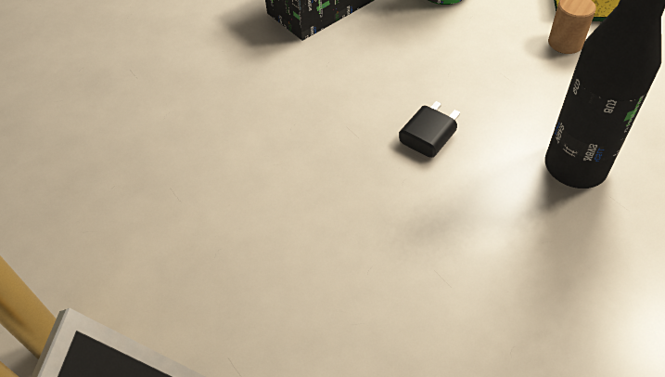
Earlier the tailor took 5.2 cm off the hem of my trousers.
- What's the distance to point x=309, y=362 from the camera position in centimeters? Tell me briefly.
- Maybe 49.3 cm.
